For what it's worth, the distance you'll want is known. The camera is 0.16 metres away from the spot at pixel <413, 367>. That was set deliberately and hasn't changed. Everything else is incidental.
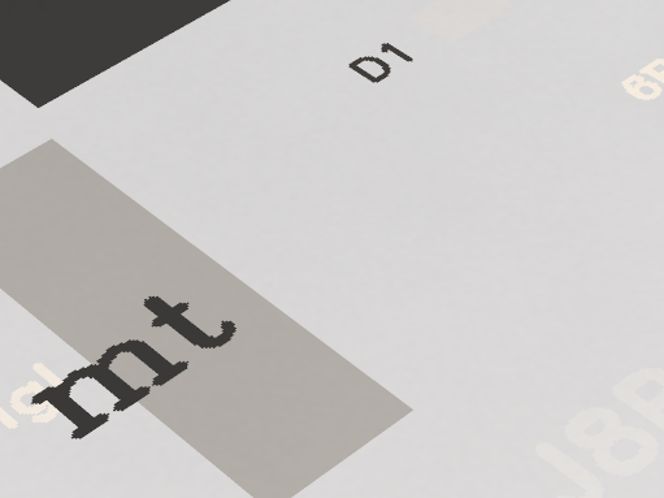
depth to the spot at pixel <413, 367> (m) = 0.16
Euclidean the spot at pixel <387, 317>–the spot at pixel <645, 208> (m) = 0.02
